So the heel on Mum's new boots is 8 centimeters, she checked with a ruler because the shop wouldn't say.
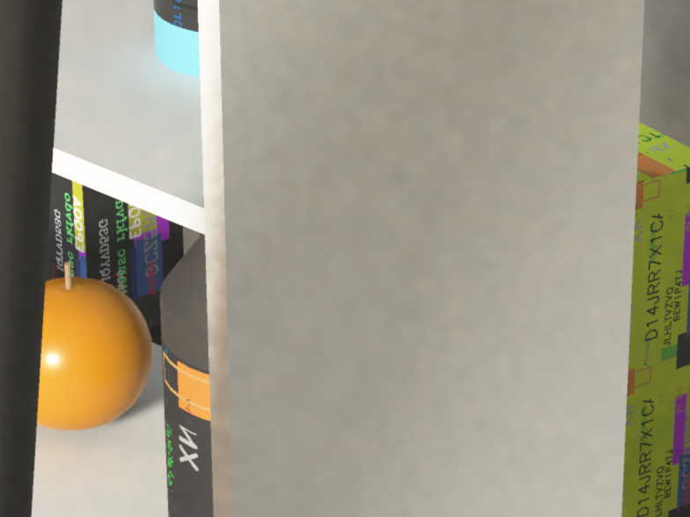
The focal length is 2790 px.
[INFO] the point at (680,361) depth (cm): 133.5
